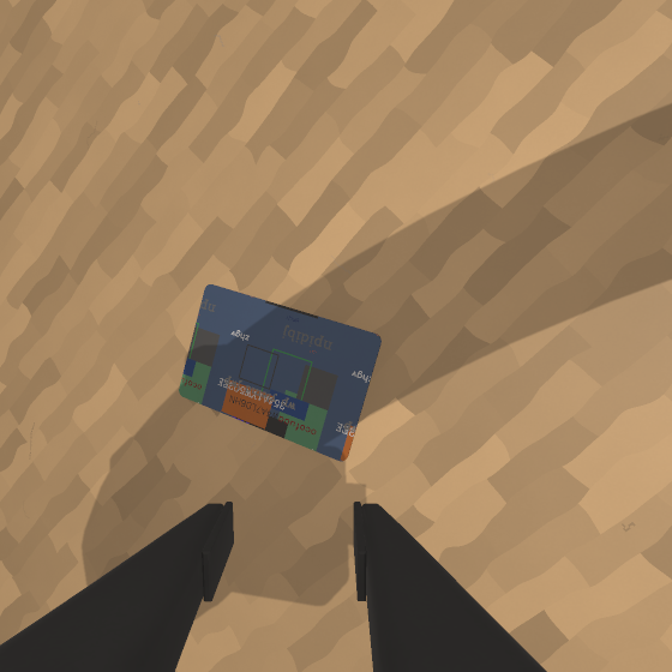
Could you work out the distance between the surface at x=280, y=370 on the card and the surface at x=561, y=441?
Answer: About 0.111 m, straight-line.
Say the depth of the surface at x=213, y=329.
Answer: Maybe 0.203 m.
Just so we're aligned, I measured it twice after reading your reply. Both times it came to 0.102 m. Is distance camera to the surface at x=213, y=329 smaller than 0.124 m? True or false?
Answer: true
